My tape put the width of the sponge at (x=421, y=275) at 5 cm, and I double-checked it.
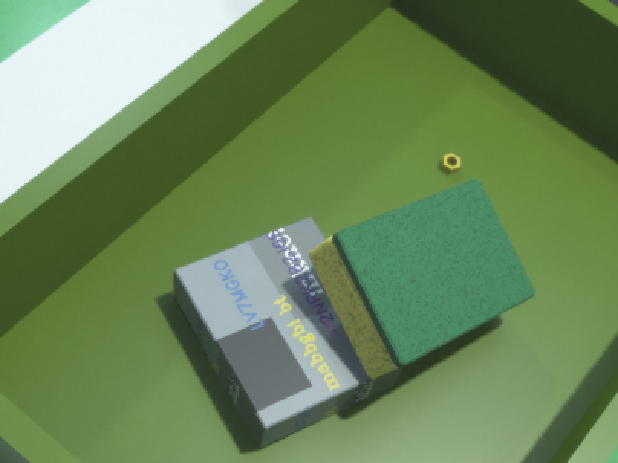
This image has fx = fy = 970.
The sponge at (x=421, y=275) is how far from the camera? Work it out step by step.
Physical span = 5.0 cm (as stated)
Edge pixels: (391, 212), (454, 337)
Span in pixels = sqrt((454 - 391)^2 + (337 - 212)^2) = 140 px
Depth = focal length * physical span / span in pixels = 970 * 5.0 / 140 = 34.6 cm
